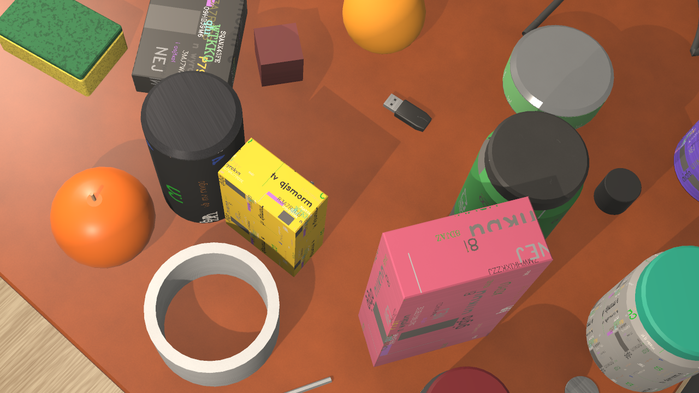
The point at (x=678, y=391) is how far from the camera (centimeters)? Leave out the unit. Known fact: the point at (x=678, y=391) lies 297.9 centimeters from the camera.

297.9

